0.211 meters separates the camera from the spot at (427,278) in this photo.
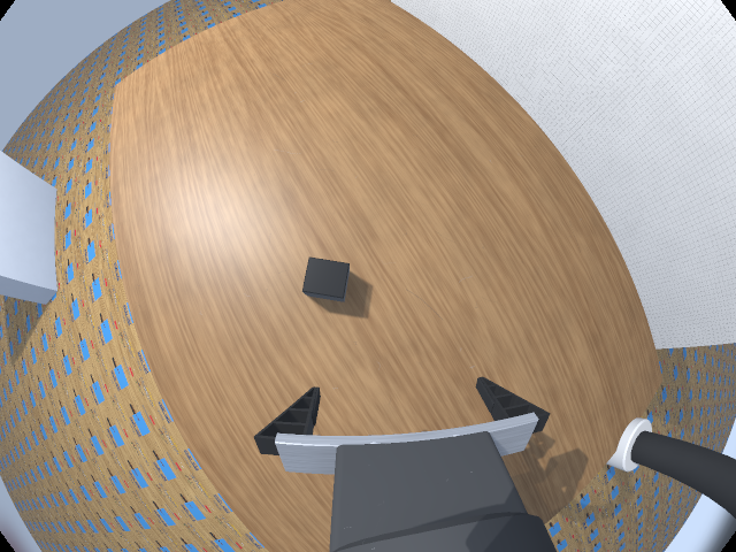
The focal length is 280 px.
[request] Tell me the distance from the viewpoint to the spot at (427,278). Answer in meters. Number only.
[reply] 0.211
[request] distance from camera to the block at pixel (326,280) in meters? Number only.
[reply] 0.183
